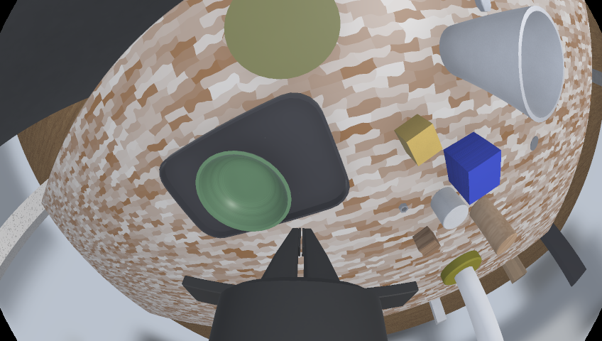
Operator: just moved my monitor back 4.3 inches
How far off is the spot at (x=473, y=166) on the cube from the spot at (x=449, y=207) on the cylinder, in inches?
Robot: That's roughly 2.3 inches.
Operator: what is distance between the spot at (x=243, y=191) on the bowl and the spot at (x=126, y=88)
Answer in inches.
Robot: Around 6.6 inches, point to point.
